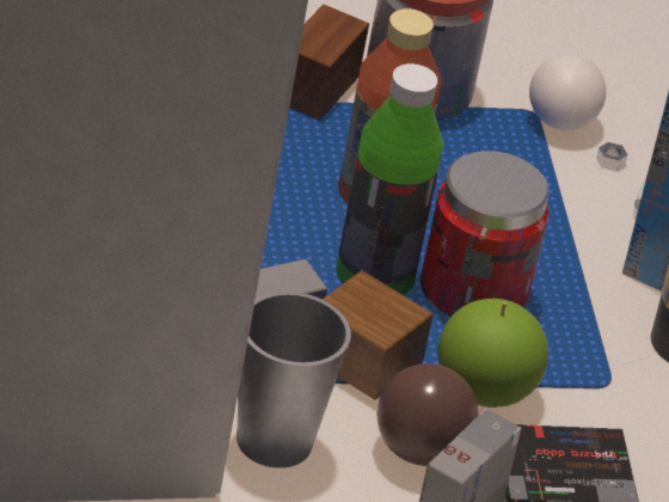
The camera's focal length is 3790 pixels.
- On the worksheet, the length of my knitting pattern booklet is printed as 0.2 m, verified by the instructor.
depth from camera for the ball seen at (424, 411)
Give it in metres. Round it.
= 2.4
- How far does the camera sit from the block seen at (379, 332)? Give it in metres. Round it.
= 2.5
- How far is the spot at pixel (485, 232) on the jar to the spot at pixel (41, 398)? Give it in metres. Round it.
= 0.4
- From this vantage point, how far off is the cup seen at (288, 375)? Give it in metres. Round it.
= 2.4
